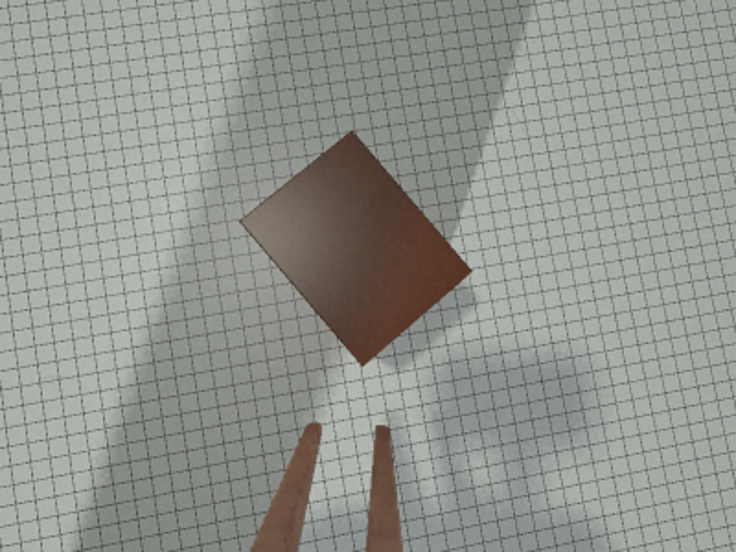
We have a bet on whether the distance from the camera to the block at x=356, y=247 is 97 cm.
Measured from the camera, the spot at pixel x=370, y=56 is 25.9 cm away.
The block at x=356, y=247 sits 17.6 cm from the camera.
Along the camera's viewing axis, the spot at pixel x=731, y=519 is 25.1 cm out.
